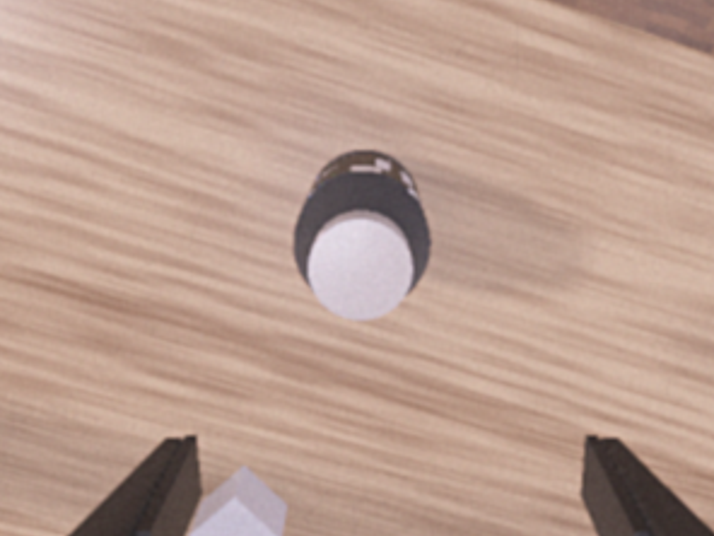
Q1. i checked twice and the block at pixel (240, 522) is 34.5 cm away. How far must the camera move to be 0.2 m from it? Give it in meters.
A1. 0.145 m

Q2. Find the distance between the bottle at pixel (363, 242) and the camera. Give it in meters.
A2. 0.234 m

